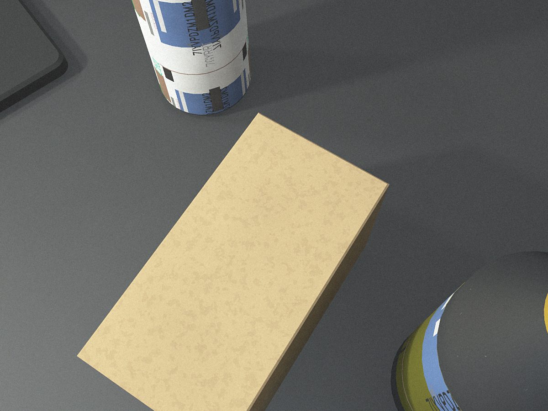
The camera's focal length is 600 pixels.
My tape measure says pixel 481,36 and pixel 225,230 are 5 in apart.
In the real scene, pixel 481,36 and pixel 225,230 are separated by 5 in, point to point.
